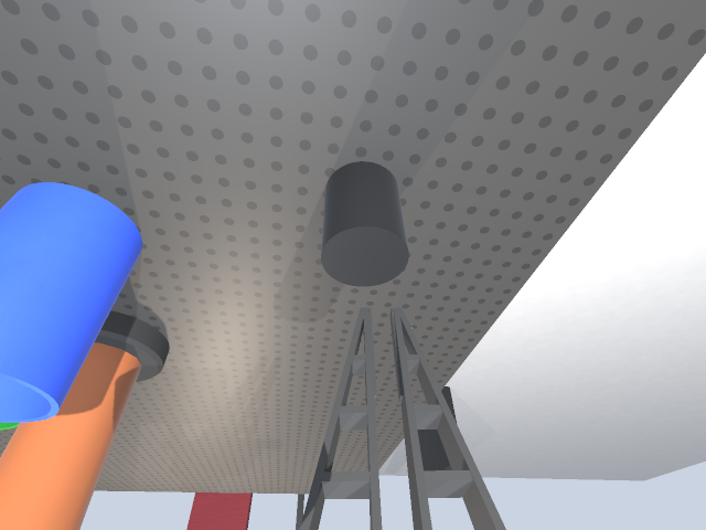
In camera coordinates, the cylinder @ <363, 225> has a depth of 0.154 metres.
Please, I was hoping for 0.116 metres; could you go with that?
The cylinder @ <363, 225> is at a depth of 0.154 metres.
